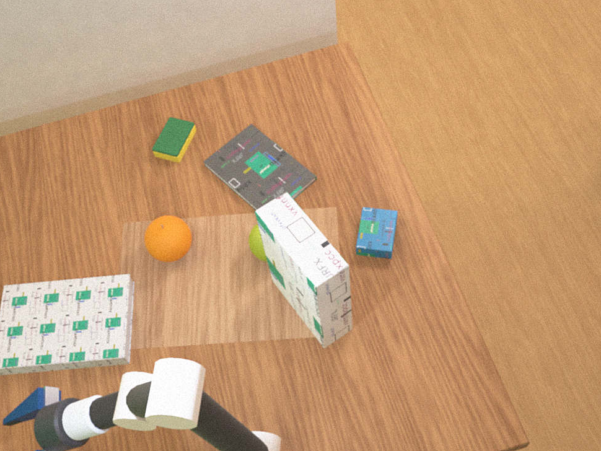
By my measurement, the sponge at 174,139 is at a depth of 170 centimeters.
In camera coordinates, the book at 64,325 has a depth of 147.6 centimeters.
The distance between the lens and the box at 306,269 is 123.1 centimeters.
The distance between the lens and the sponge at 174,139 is 170 centimeters.
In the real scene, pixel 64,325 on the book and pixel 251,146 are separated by 56.1 centimeters, point to point.
